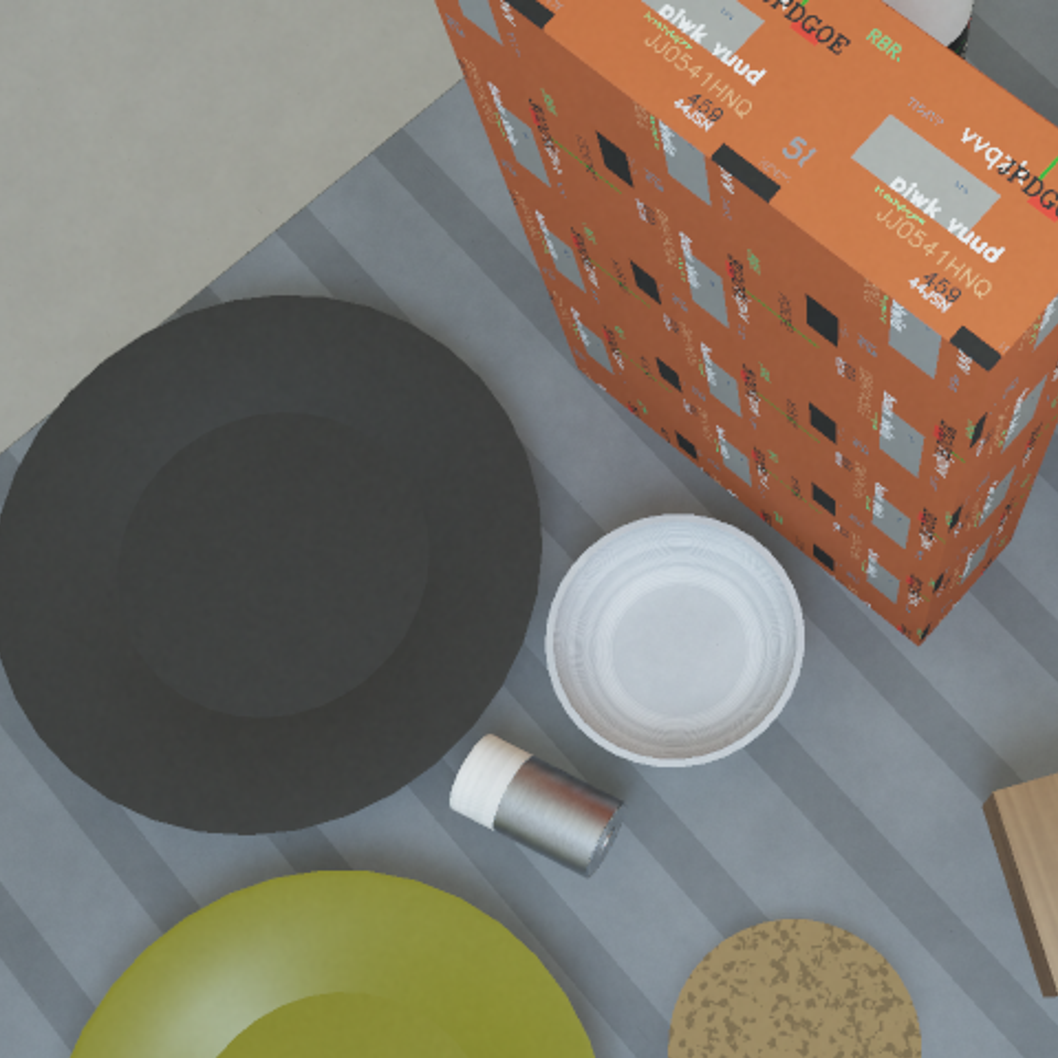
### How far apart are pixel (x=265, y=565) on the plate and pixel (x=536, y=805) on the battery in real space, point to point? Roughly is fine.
about 16 cm

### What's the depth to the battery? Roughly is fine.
about 59 cm

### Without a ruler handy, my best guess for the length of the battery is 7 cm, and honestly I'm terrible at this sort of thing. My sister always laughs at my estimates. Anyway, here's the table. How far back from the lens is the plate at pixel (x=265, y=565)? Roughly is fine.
about 65 cm

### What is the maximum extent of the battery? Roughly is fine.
about 6 cm

